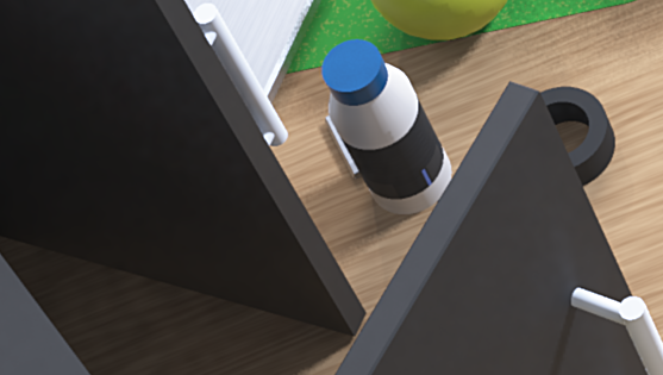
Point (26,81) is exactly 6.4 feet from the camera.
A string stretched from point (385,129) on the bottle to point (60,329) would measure 0.8 feet.
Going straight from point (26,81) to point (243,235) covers 0.5 feet.
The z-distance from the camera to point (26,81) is 6.4 feet.
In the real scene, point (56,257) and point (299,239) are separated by 0.8 feet, point to point.
